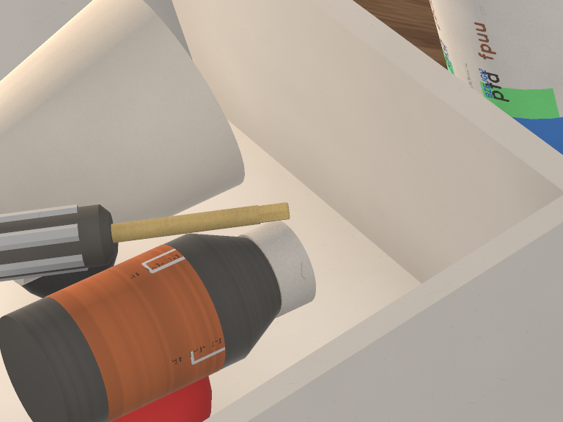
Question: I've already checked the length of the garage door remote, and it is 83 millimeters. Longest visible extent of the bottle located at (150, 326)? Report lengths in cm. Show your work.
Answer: Depth ≈ 90.6 cm
Edge pixels: (14, 388), (307, 253)
Size in pixels = √((307 - 14)² + (388 - 253)²) = 323 px
Focal length ≈ 2780 px
Real size = depth · size in pixels / focal length = 90.6 · 323 / 2780 = 10.5 cm
